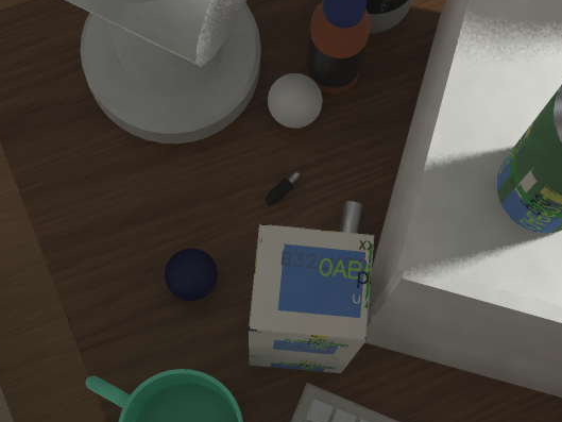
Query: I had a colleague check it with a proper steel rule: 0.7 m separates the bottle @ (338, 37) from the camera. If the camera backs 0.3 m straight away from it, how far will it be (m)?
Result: 1
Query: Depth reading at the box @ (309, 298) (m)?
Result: 0.582
